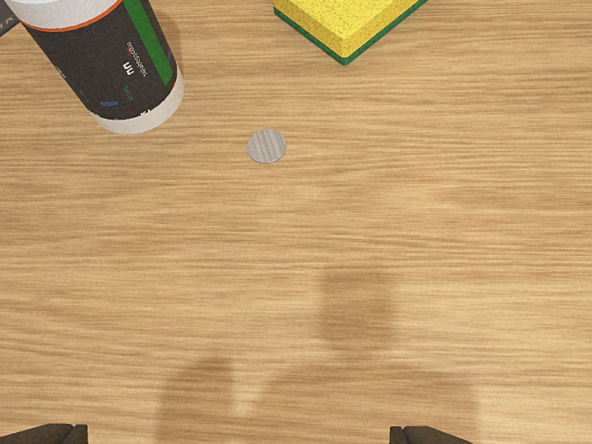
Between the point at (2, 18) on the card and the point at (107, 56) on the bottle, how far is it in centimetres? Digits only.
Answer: 17.8
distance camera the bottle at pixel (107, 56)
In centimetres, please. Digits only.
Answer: 26.1
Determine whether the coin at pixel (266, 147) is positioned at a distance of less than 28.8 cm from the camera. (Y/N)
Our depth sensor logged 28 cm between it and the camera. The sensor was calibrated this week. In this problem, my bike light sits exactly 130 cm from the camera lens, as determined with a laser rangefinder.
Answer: Y.
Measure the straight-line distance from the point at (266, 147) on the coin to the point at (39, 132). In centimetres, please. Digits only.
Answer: 14
